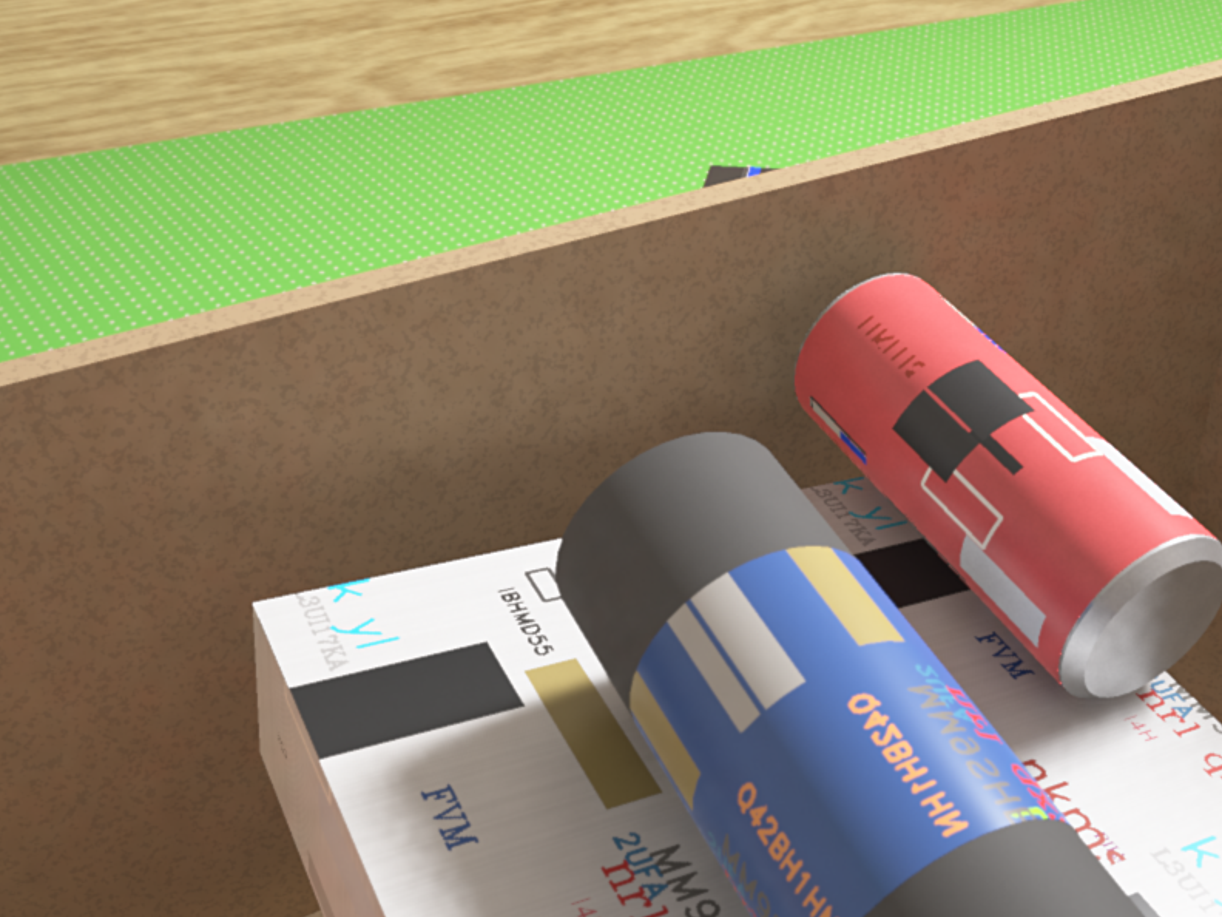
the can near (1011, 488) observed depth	38 cm
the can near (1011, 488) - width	5 cm
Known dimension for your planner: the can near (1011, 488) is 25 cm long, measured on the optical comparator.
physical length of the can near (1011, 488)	25 cm
